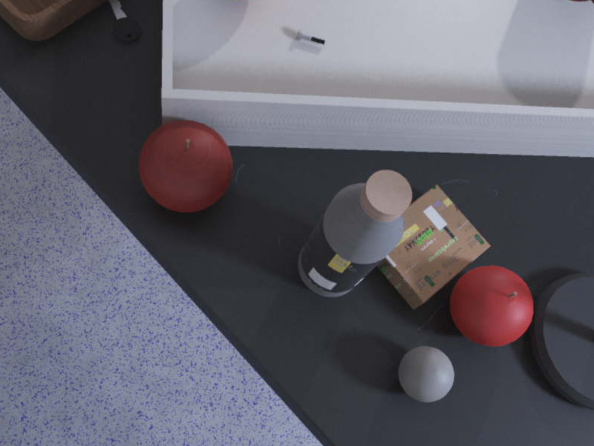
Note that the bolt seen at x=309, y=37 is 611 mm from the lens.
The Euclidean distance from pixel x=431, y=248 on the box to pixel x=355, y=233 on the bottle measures 141 mm.
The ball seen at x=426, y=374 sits 484 mm from the camera.
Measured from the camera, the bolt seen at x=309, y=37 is 611 mm away.
